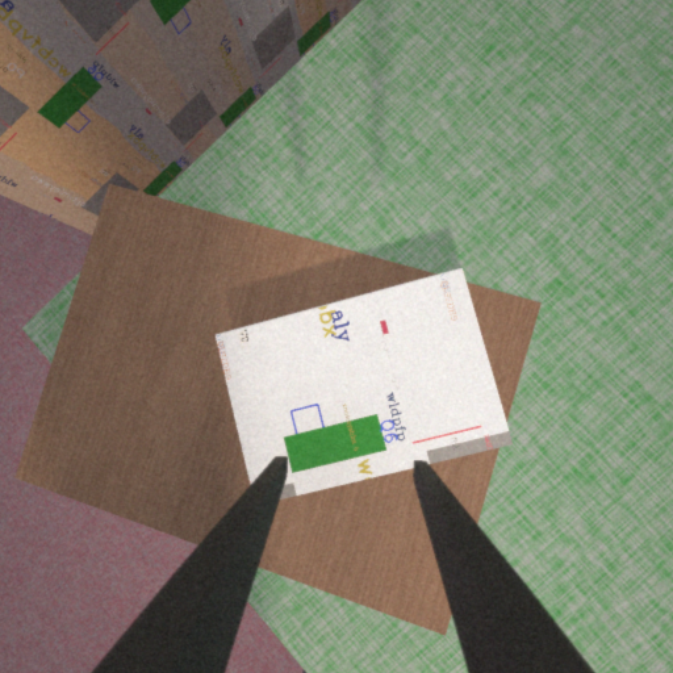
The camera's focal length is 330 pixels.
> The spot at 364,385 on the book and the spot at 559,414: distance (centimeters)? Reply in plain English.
roughly 15.4 cm
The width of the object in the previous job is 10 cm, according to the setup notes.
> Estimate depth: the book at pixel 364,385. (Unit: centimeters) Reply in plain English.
Approximately 22.3 cm.
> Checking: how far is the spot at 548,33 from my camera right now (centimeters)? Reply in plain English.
It's about 26.4 cm away.
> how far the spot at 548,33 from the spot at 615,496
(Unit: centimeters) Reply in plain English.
Estimated: 36.5 cm.
